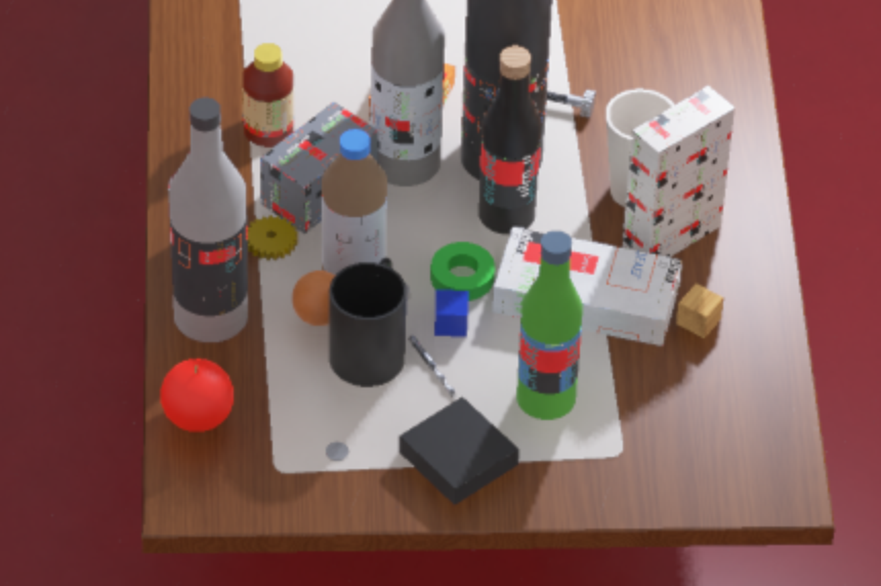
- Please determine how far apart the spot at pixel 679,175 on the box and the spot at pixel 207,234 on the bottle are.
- About 0.49 m.
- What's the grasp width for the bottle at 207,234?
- It's about 0.07 m across.
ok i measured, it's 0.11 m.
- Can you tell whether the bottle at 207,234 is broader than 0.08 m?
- yep
